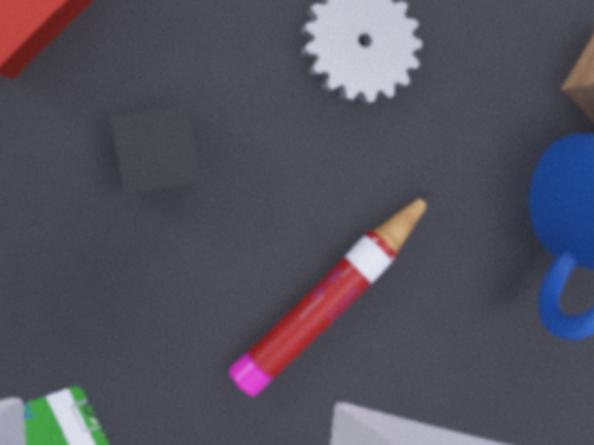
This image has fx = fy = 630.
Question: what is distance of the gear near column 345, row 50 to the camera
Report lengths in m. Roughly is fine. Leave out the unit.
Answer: 0.27

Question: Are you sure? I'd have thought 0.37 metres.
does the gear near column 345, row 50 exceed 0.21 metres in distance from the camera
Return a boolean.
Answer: True

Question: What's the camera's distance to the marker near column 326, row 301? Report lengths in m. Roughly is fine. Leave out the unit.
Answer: 0.27

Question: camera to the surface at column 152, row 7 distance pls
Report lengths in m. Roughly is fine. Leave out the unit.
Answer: 0.26

